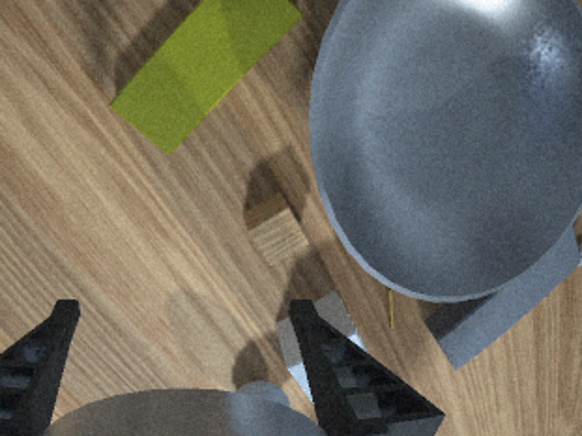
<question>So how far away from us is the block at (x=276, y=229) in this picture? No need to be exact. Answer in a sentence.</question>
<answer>It's roughly 8 in from the lens.</answer>
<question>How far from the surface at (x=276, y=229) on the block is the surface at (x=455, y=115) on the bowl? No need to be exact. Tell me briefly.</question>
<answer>roughly 5 in</answer>
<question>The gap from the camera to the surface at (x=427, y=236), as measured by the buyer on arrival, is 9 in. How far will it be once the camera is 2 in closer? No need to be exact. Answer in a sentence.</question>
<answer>That would be 7 in.</answer>
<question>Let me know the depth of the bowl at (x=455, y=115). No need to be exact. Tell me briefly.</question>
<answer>9 in from the camera.</answer>
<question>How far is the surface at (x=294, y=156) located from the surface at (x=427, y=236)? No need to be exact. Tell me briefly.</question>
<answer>3 in</answer>
